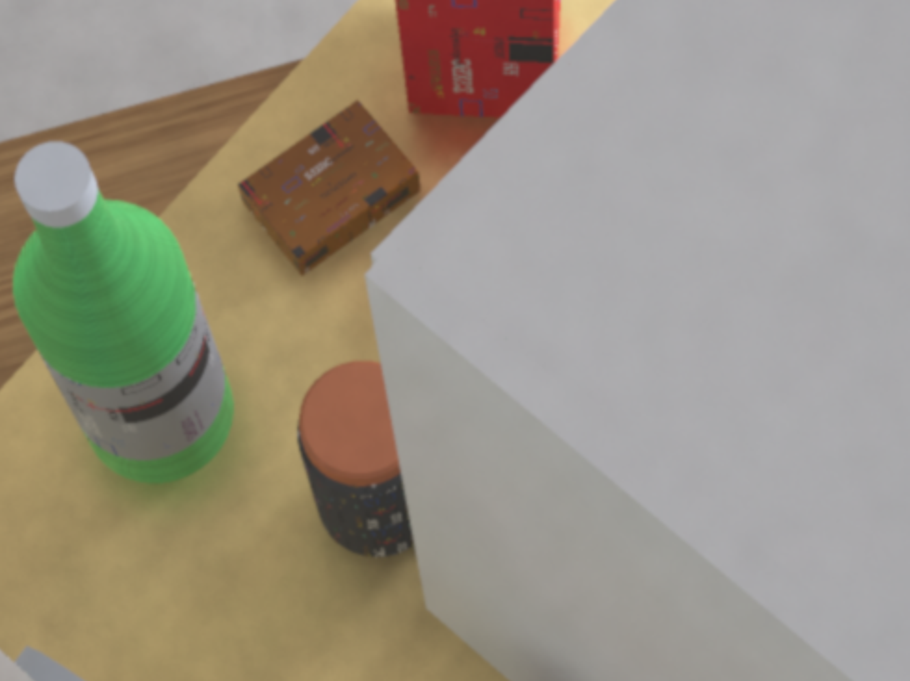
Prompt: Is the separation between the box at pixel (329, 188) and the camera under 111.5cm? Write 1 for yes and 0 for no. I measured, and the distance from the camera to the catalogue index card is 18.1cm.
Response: 0

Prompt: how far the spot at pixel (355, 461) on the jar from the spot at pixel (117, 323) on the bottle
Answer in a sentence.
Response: They're about 12.7cm apart.

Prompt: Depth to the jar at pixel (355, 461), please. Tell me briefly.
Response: Estimated at 116.4cm.

